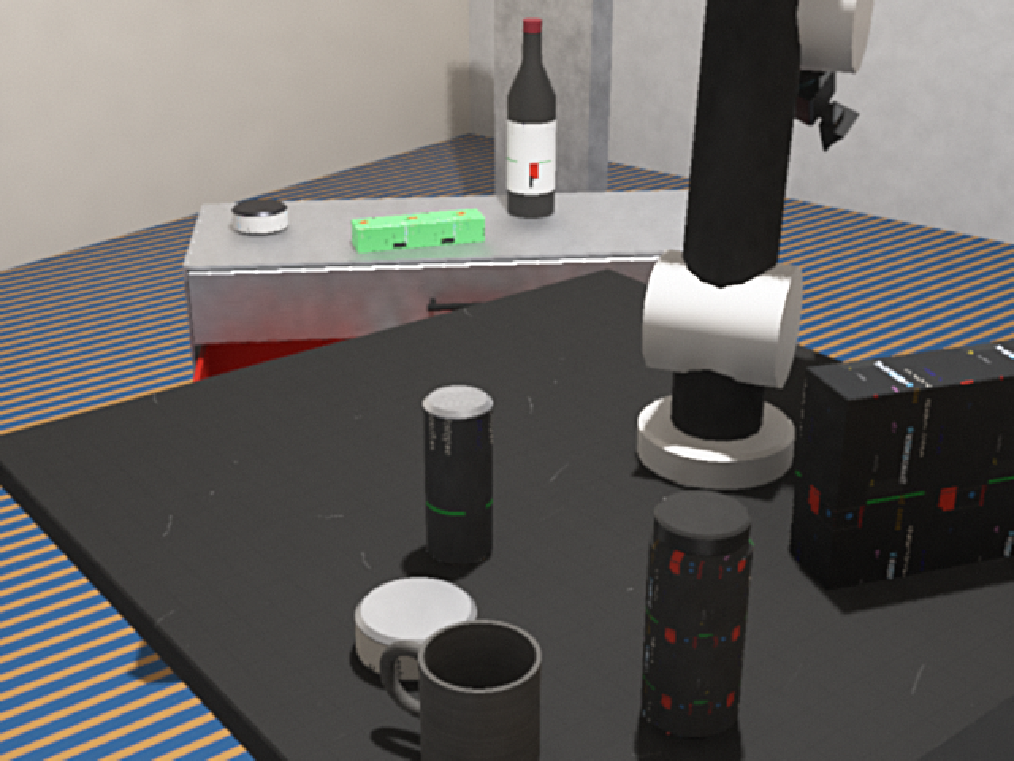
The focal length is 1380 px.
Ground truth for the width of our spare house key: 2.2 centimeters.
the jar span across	6.3 centimeters
